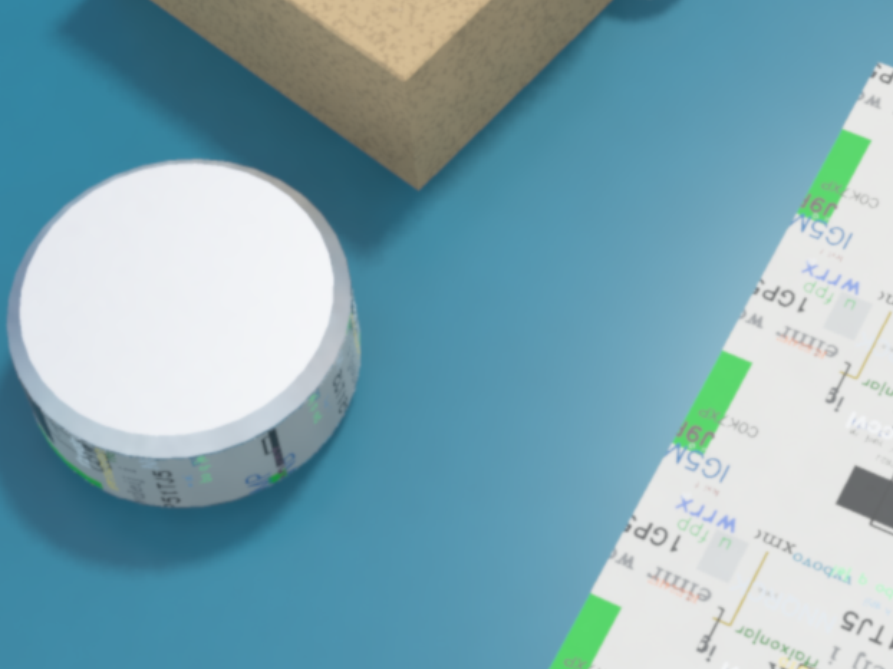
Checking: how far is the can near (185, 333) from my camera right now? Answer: 66.5 centimeters
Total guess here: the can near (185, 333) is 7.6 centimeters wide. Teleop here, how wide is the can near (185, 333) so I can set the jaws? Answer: 8.3 centimeters
